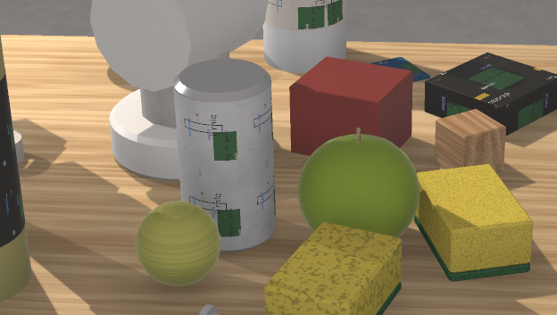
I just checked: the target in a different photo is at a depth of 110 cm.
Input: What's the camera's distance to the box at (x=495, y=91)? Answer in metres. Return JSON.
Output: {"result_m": 1.094}
